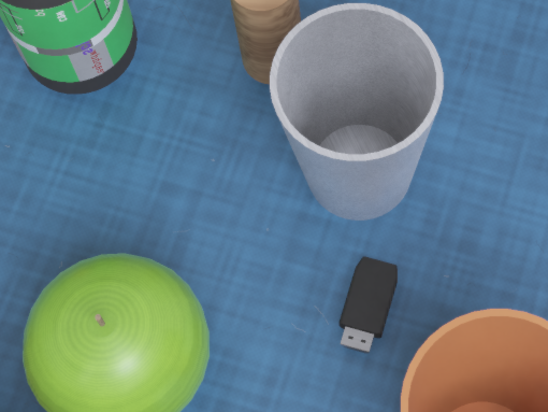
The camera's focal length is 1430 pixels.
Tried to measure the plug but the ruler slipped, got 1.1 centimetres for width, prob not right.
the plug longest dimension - 4.4 centimetres
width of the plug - 2 centimetres
